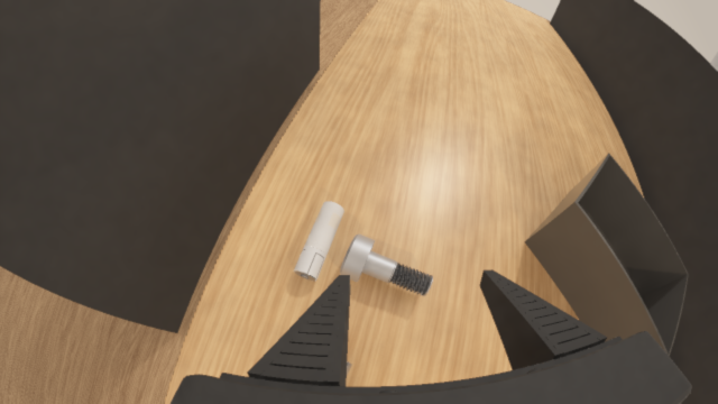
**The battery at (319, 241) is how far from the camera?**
Approx. 23cm.

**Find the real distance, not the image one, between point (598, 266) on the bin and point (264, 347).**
Approx. 30.7cm.

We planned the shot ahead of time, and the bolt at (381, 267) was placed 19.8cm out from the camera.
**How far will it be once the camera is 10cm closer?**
9.8cm.

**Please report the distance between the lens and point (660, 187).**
Approx. 28.8cm.

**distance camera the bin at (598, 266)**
Approx. 17.4cm.

